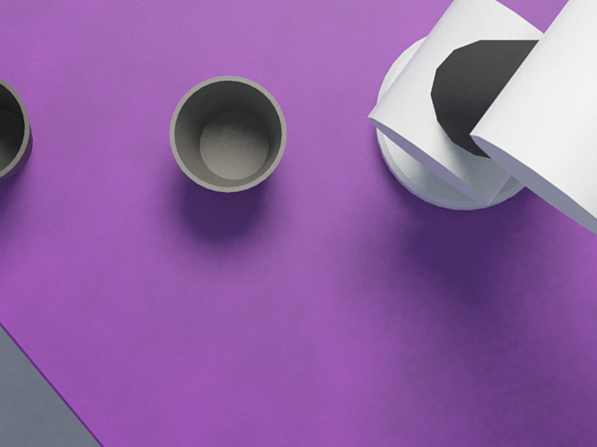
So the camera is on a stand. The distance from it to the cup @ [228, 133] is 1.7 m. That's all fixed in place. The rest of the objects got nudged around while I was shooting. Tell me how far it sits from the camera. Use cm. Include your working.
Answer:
Depth = 170.0 cm (your figure)
So the depth is 170.0 cm.
